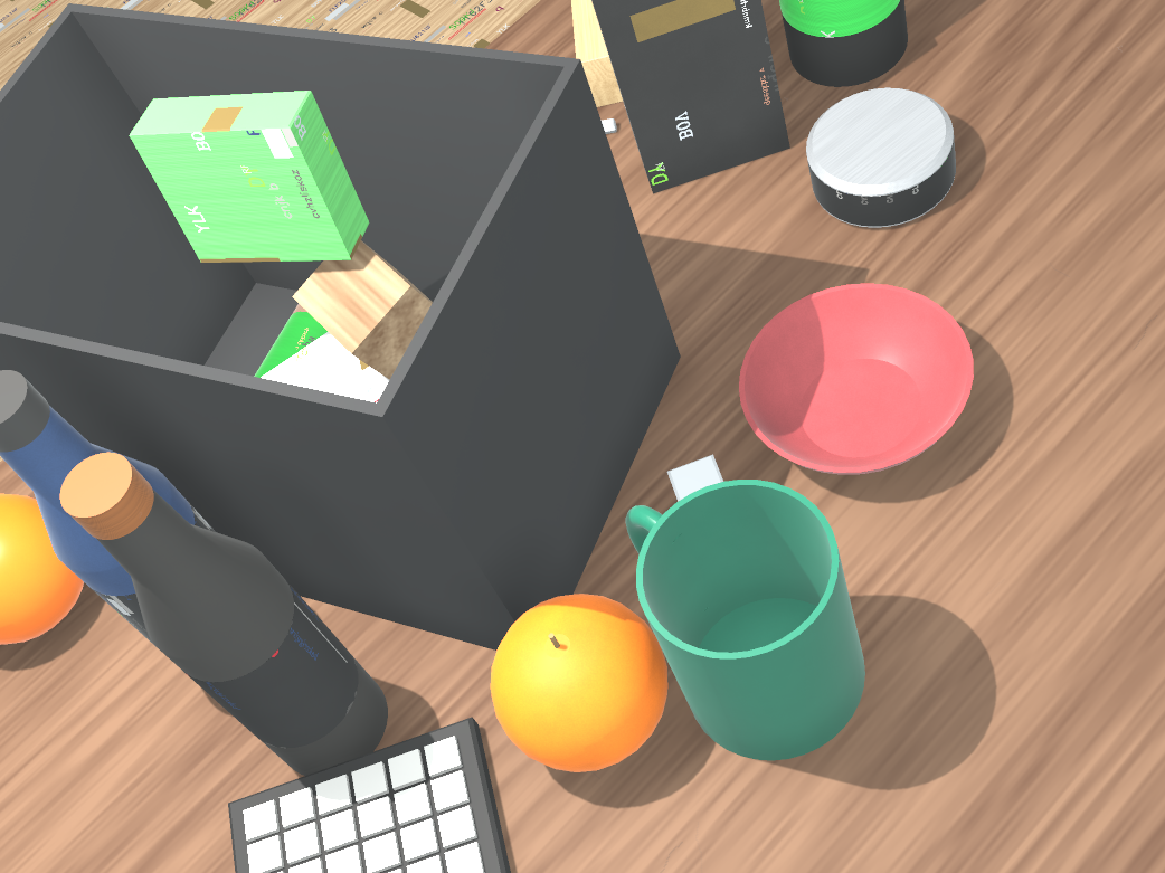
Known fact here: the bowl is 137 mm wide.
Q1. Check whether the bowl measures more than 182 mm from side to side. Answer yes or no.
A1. no

